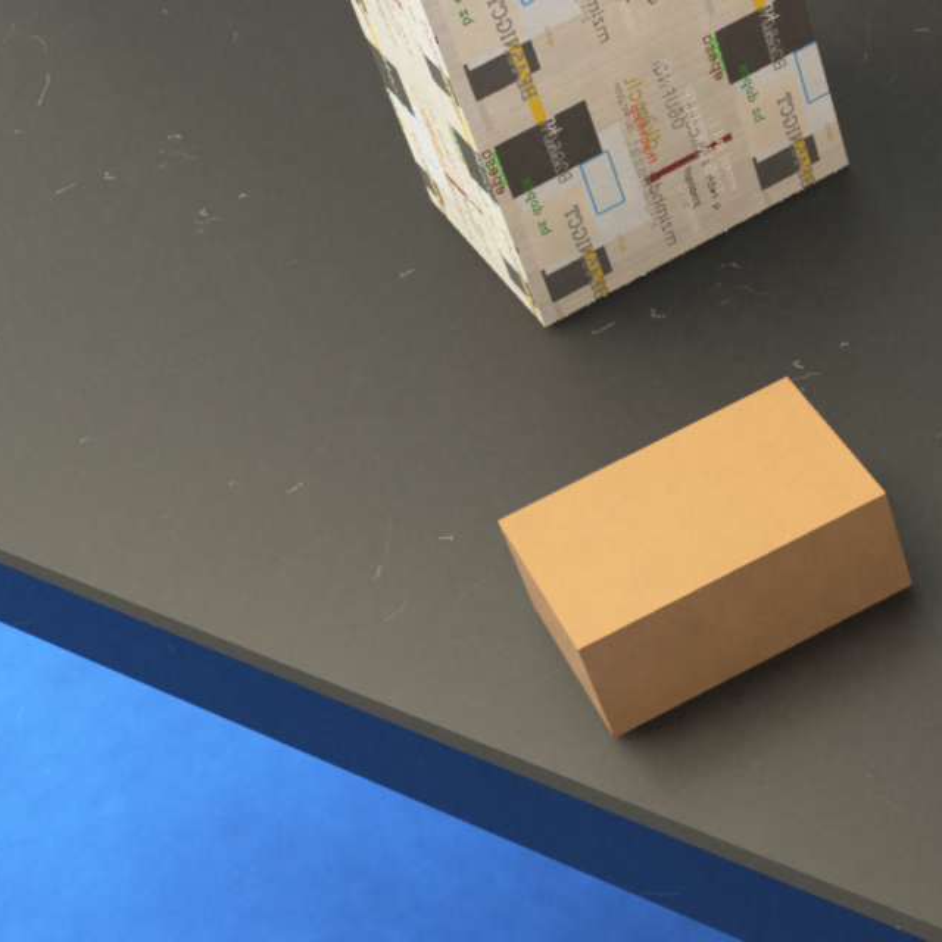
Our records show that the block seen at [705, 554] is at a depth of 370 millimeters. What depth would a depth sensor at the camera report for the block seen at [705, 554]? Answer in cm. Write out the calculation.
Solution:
Depth ≈ 37.0 cm (given)
Answer: 37.0 cm
